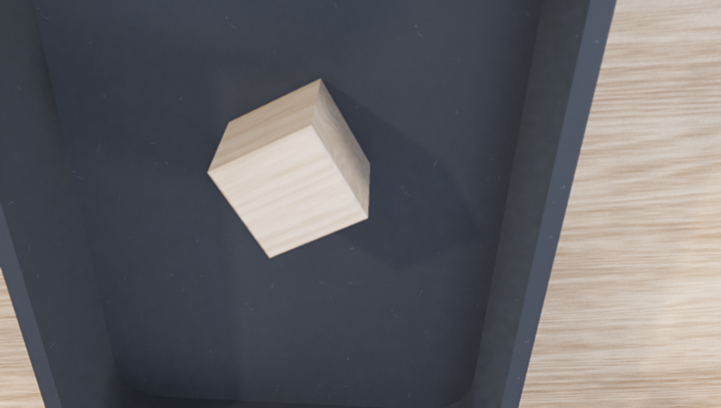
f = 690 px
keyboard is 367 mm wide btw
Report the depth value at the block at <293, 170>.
about 180 mm

